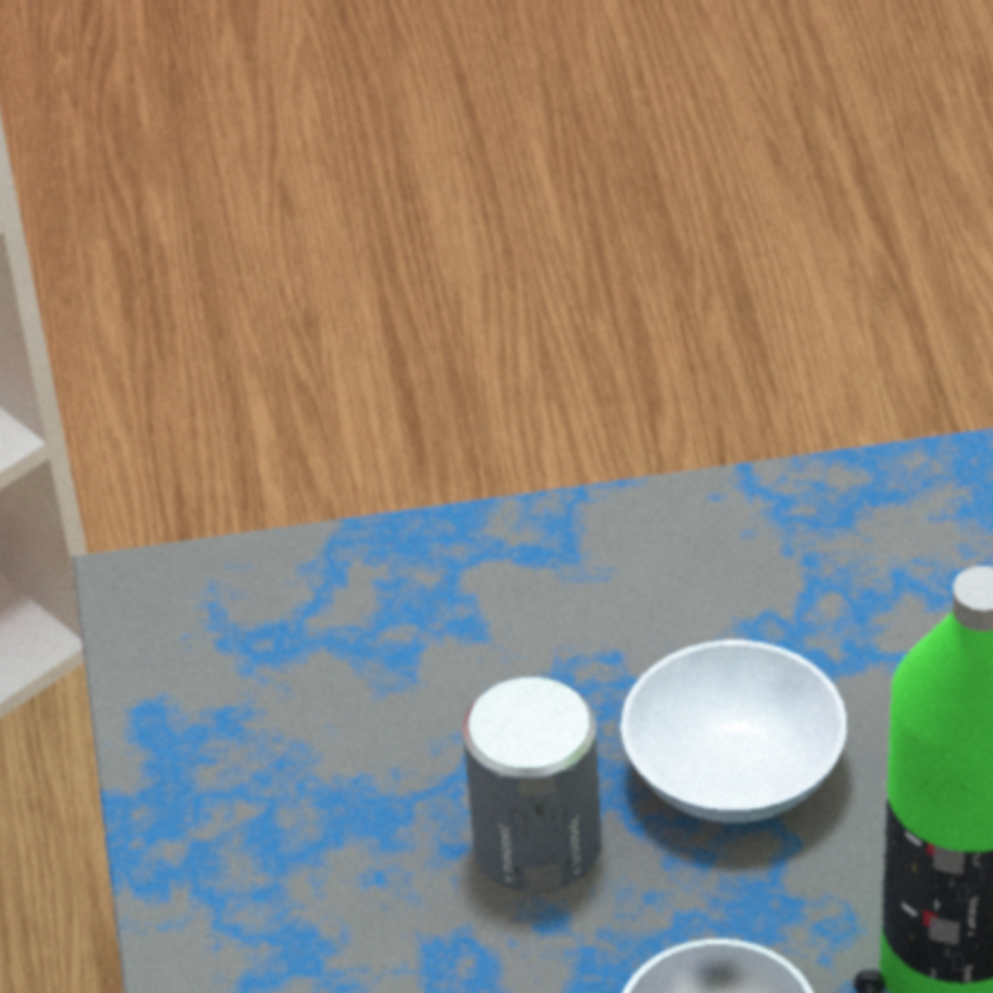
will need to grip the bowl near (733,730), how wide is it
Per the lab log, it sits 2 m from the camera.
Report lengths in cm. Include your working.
Depth ≈ 200.0 cm, as given
Edge pixels: (623, 731), (844, 731)
Span in pixels = 844 − 623 = 221 px
Focal length ≈ 3690 px
Actual span = depth × span in pixels / focal length = 200.0 × 221 / 3690 = 12.0 cm
